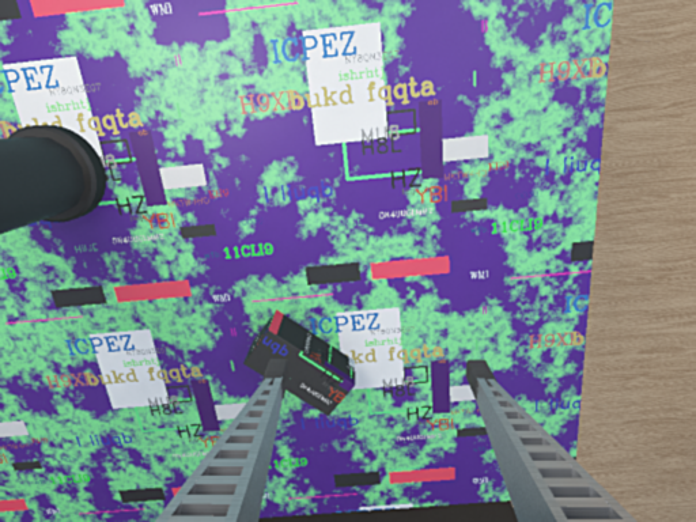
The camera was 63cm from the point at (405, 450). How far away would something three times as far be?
That would be 189cm.
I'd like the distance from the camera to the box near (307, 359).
Depth: 51.7cm.
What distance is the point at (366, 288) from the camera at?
55cm from the camera.
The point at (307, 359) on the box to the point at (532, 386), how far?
Straight line: 31.5cm.
